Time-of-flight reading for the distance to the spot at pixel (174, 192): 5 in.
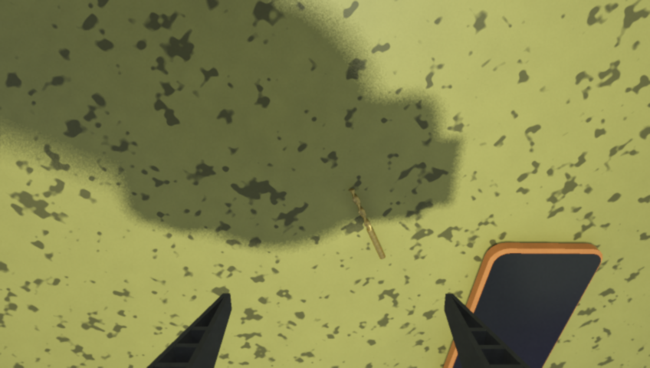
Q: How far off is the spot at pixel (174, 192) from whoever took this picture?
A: From what you told me, 5 in.
